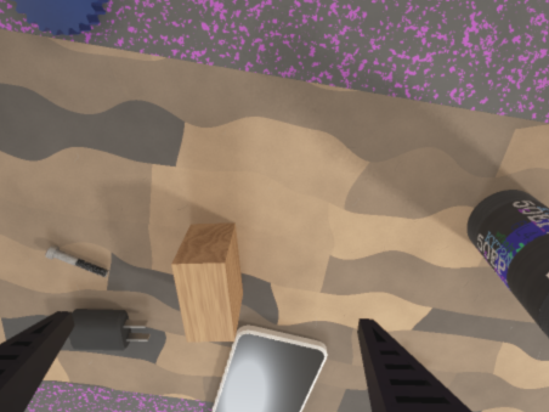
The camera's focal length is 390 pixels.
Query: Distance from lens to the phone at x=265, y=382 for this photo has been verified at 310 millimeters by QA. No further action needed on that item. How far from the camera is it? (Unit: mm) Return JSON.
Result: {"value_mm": 310}
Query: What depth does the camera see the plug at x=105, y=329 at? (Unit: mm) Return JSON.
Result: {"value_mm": 277}
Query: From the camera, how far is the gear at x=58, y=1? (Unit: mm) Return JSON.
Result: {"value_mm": 191}
